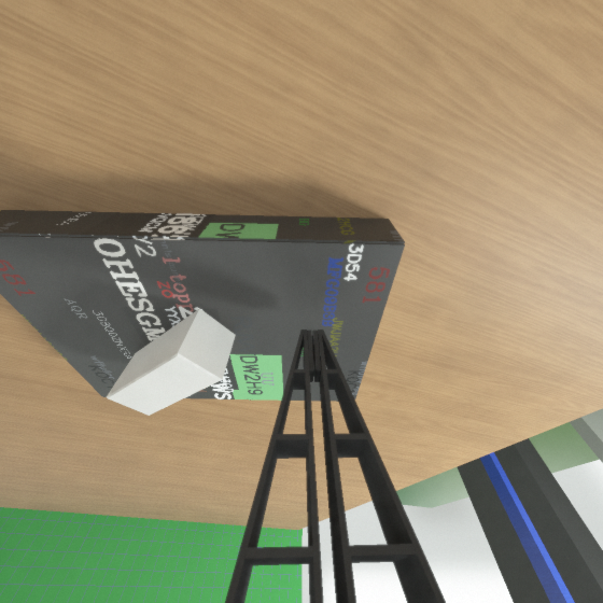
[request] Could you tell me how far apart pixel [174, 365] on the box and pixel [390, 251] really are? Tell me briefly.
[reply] Looks like 4.3 inches.
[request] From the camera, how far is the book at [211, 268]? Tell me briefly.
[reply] Maybe 4.5 inches.
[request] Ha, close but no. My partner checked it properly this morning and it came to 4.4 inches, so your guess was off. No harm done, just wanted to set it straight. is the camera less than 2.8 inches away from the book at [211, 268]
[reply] No.
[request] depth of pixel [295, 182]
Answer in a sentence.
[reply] The camera is 4.5 inches from pixel [295, 182].
